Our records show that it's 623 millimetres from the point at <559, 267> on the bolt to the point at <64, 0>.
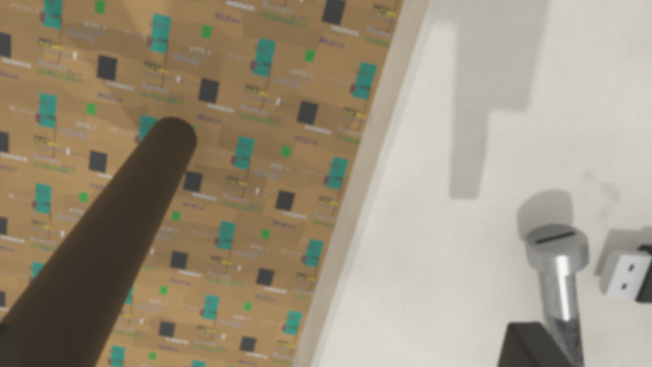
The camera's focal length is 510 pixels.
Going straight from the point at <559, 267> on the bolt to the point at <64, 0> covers 623 millimetres.
